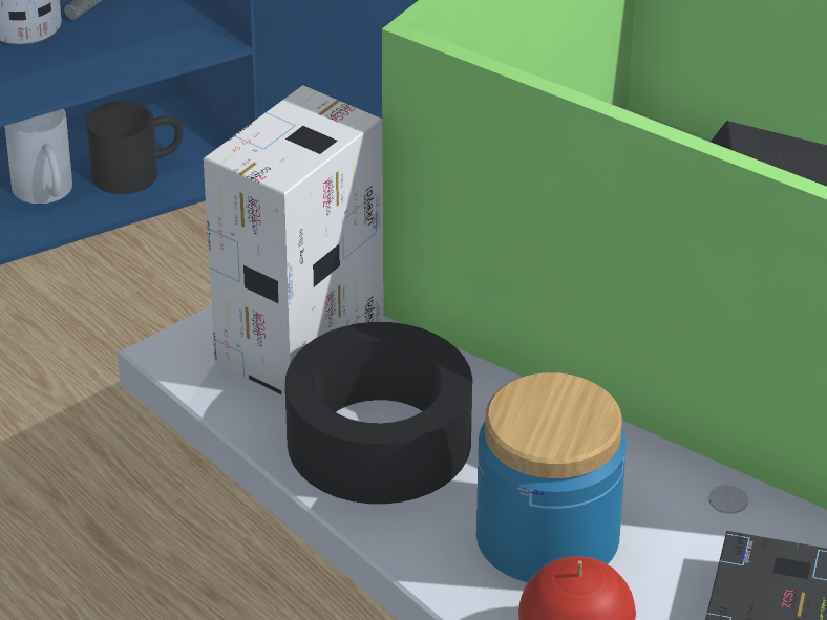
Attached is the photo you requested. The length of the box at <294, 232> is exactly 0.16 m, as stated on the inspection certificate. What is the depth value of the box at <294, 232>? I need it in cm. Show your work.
Physical size = 16.0 cm (as stated)
Endpoints: (293, 92), (293, 358)
Apparent size = 358 - 92 = 266 px
Focal length ≈ 2680 px
Depth = focal length · physical size / apparent size = 2680 · 16.0 / 266 = 161.2 cm
